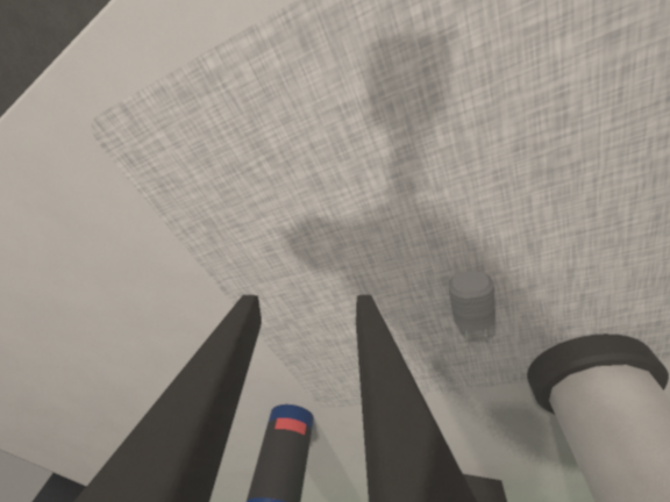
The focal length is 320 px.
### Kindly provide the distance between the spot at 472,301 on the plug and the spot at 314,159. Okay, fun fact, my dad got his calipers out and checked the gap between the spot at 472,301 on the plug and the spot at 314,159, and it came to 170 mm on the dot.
170 mm

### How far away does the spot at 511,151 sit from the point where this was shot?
216 mm

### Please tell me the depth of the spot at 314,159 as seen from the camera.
236 mm

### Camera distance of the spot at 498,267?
274 mm

